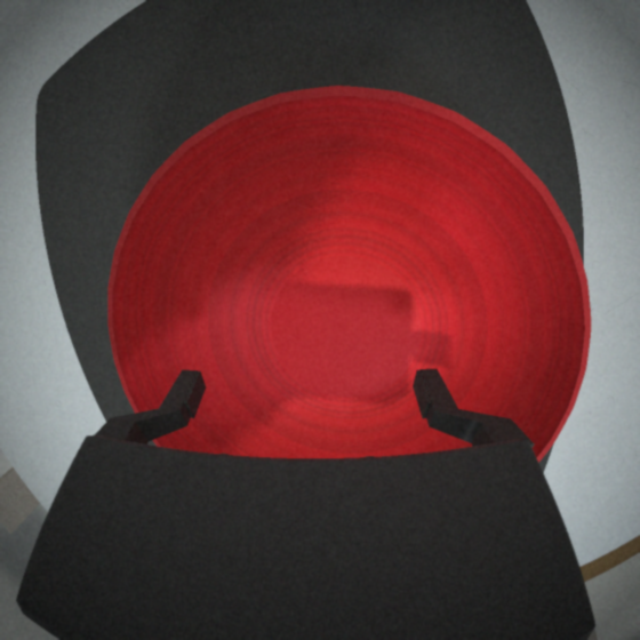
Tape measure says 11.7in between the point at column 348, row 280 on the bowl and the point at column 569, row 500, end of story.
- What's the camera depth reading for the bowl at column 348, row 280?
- 5.9in
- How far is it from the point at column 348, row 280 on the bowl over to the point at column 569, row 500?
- 11.7in
